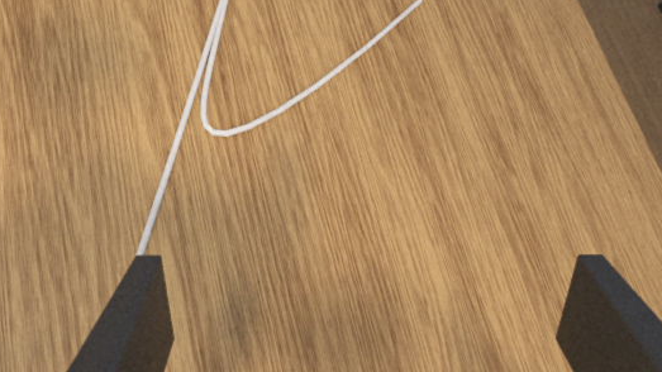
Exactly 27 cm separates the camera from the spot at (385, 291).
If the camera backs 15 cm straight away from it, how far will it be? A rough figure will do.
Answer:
42 cm.
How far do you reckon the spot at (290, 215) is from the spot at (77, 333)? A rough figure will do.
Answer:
10 cm.
